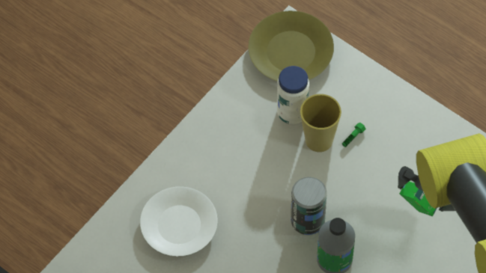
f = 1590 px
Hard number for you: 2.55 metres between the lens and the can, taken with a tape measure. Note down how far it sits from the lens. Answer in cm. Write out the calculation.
Distance = 255.0 cm (from the question)
No estimate is needed, so the answer is 255.0 cm.
